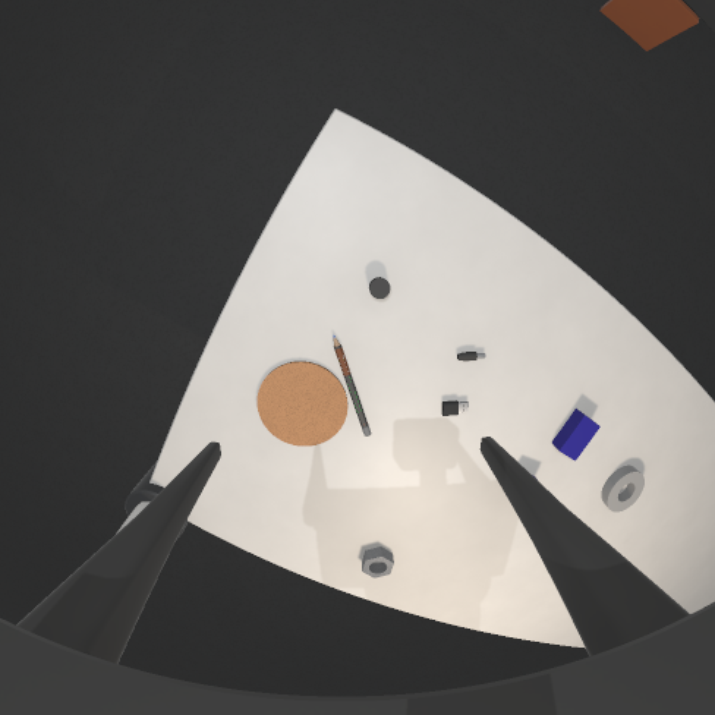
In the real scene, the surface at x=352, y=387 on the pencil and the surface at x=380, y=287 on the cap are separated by 11 centimetres, point to point.
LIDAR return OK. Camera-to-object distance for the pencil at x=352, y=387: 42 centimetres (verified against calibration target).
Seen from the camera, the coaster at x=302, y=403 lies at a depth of 42.8 centimetres.
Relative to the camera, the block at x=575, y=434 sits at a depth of 42.6 centimetres.
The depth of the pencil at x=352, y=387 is 42 centimetres.
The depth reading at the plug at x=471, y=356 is 41.1 centimetres.
